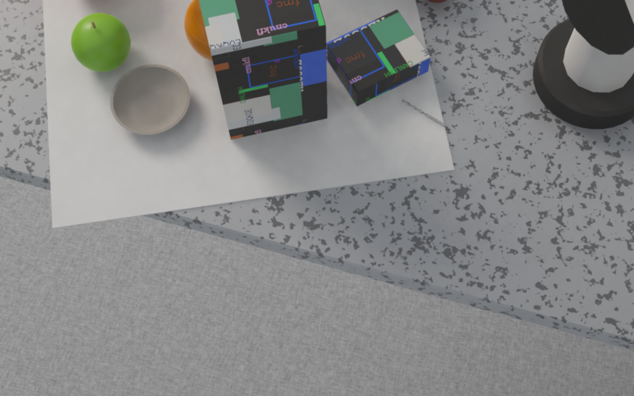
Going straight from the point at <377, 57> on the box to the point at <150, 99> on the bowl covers 9.4 inches.
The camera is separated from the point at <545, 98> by 37.6 inches.
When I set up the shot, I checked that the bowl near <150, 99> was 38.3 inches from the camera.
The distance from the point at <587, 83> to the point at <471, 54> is 5.1 inches.
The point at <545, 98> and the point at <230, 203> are 13.3 inches apart.
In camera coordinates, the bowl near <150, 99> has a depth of 38.3 inches.
